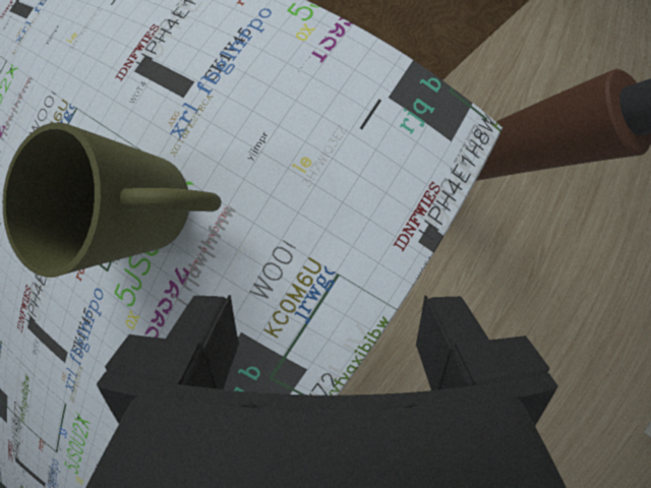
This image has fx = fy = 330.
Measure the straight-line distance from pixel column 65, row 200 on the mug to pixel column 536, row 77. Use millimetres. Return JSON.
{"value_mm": 1255}
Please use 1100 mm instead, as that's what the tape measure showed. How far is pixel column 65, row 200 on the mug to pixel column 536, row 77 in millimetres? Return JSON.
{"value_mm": 1100}
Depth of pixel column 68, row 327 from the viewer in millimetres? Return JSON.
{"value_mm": 187}
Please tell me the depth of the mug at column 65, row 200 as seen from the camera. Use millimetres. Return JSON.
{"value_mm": 133}
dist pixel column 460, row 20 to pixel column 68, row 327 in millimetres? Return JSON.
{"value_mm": 642}
